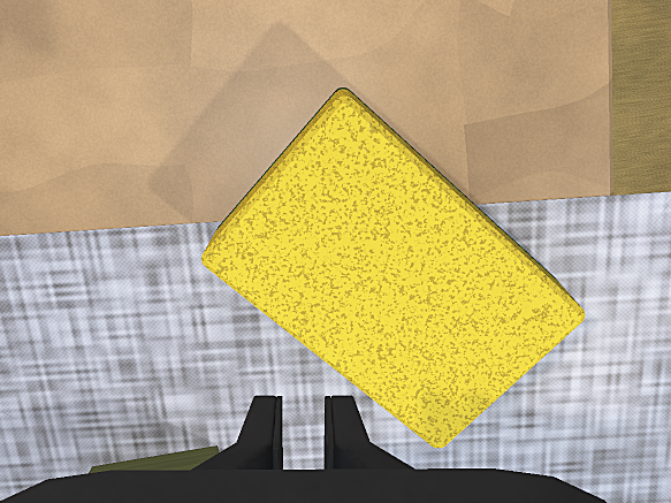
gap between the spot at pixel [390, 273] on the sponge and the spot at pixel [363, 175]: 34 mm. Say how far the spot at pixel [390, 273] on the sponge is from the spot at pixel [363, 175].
34 mm

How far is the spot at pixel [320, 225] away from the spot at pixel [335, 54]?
62 mm

